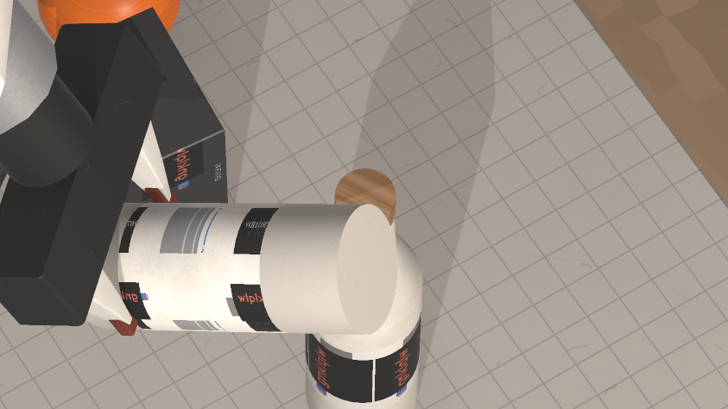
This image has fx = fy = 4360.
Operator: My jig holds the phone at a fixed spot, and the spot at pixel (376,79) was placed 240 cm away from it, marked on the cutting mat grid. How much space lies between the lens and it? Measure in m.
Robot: 2.4 m
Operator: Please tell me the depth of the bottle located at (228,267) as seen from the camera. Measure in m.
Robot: approx. 1.97 m
